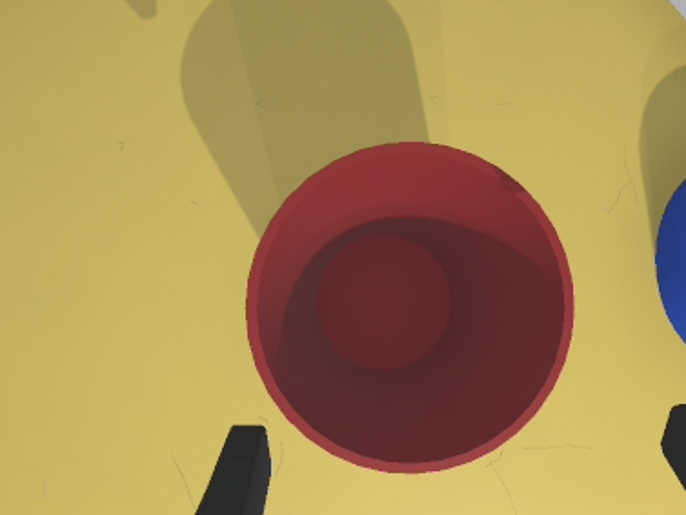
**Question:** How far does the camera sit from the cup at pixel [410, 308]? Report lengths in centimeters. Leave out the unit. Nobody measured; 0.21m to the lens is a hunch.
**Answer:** 23.3

